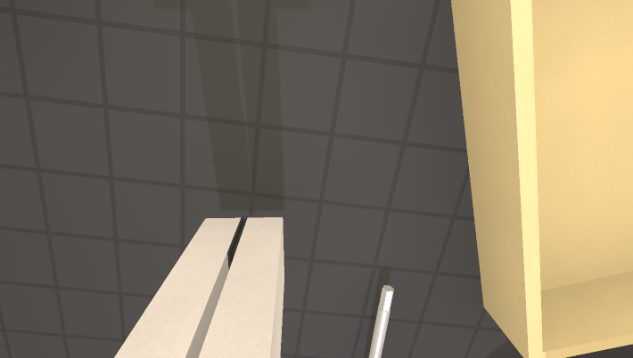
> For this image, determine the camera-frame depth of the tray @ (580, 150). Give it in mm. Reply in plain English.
It's roughly 122 mm from the lens.
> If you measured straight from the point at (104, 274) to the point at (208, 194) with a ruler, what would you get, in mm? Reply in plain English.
Somewhere around 61 mm.
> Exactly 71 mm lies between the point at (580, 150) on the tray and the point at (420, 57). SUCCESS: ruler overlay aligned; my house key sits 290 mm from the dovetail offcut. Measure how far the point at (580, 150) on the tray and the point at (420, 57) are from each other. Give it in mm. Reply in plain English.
I get 71 mm.
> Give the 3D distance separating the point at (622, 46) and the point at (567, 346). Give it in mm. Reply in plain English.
Straight line: 106 mm.
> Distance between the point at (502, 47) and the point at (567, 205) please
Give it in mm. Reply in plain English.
I get 80 mm.
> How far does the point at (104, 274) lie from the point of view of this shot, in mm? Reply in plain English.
133 mm from the camera.
